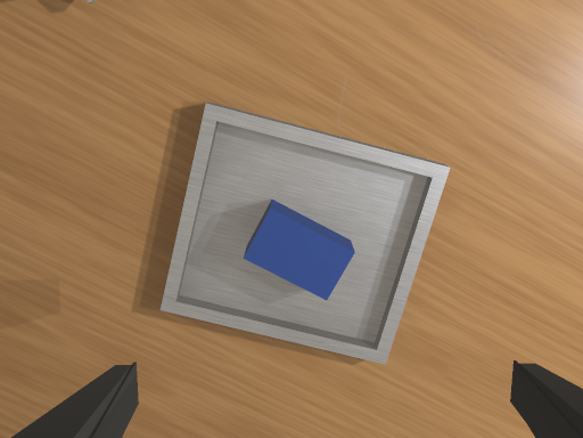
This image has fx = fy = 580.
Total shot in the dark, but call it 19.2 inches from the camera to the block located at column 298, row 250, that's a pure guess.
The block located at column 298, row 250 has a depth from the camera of 10.6 inches.
